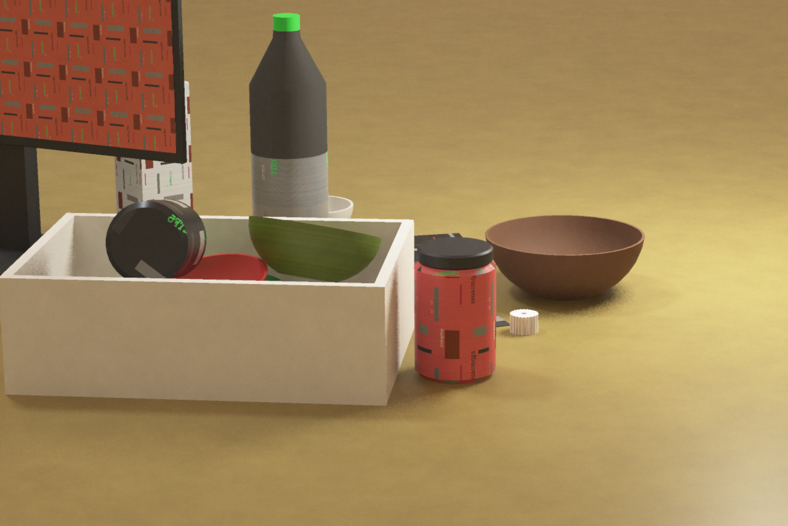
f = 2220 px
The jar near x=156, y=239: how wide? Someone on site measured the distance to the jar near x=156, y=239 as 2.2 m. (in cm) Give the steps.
Distance ~ 220.0 cm (your figure)
Endpoints: (156, 199), (156, 278)
Size in pixels = 278 - 199 = 79 px
Actual size = distance * size in pixels / focal length = 220.0 * 79 / 2220 = 7.8 cm
